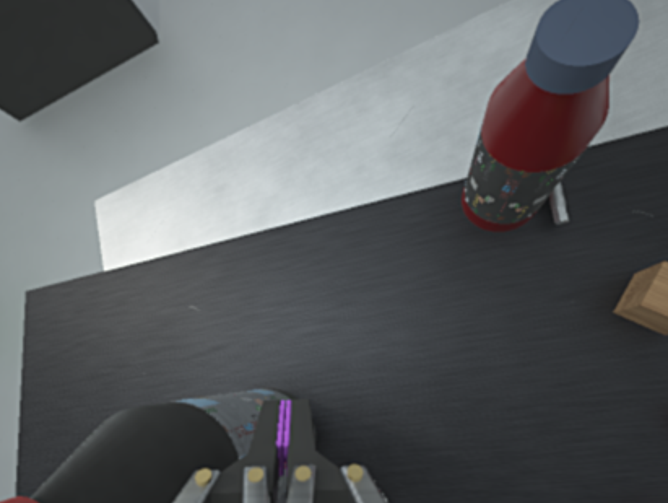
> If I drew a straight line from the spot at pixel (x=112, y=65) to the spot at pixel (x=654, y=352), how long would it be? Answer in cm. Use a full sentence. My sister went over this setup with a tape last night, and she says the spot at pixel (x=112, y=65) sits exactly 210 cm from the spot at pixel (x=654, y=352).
Taking depth into account, the spot at pixel (x=112, y=65) and the spot at pixel (x=654, y=352) are 210 cm apart.
